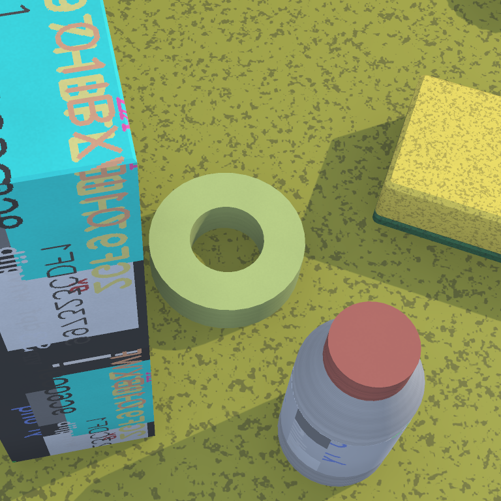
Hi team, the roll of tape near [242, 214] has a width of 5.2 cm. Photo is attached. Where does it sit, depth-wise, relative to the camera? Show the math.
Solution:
Physical span = 5.2 cm, as given
Edge pixels: (149, 250), (304, 250)
Span in pixels = 304 - 149 = 155 px
Focal length ≈ 980 px
Distance = focal length · physical span / span in pixels = 980 · 5.2 / 155 = 32.9 cm
